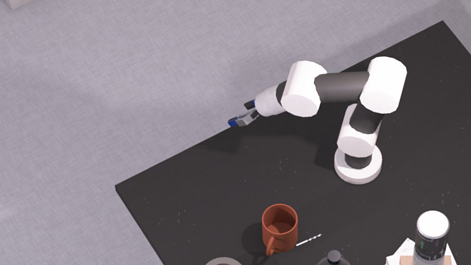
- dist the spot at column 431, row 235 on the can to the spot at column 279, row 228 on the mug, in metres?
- 0.5 meters.
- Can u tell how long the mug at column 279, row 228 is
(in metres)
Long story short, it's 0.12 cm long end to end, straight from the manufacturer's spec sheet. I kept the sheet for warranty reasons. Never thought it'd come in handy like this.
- 0.12 cm can't be right. It looks like about 0.12 meters.
